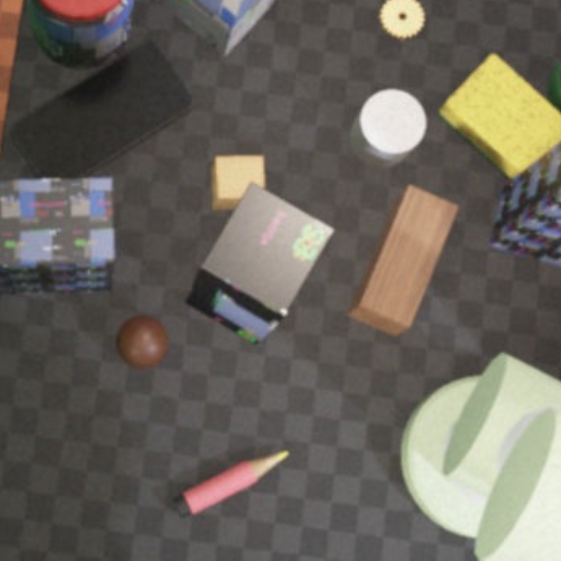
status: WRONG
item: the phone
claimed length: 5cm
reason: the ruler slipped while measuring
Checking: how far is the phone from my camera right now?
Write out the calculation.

Physical size ≈ 14.9 cm
Edges: (28, 162), (176, 70)
Apparent size = √((176 - 28)² + (162 - 70)²) = 174 px
Focal length ≈ 1530 px
Depth = focal length · physical size / apparent size = 1530 · 14.9 / 174 = 131.0 cm
